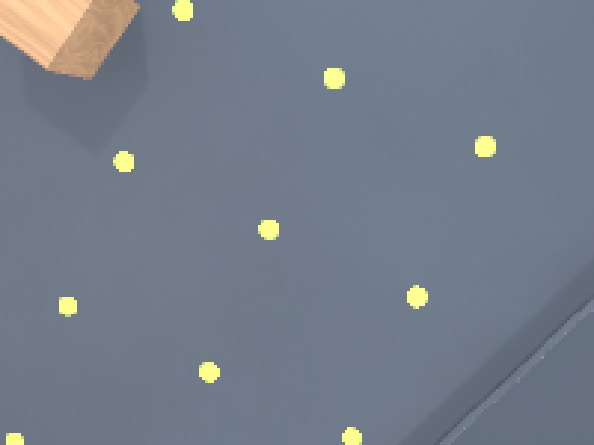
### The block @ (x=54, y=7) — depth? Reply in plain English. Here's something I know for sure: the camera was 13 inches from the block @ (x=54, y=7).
Relative to the camera, the block @ (x=54, y=7) sits at a depth of 13 inches.

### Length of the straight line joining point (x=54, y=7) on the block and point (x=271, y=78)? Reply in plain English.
A straight line from point (x=54, y=7) on the block to point (x=271, y=78) would be 3.3 inches long.

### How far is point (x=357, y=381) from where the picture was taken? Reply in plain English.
Point (x=357, y=381) is at a depth of 13.9 inches.

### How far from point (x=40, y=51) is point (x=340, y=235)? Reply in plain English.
Taking depth into account, point (x=340, y=235) and point (x=40, y=51) are 5.2 inches apart.

